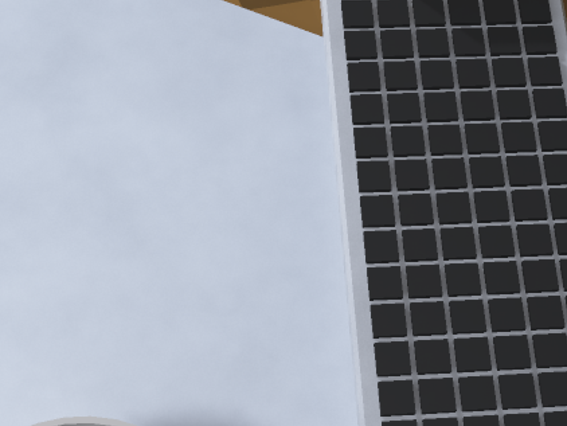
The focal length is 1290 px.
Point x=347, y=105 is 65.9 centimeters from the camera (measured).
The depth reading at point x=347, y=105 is 65.9 centimeters.
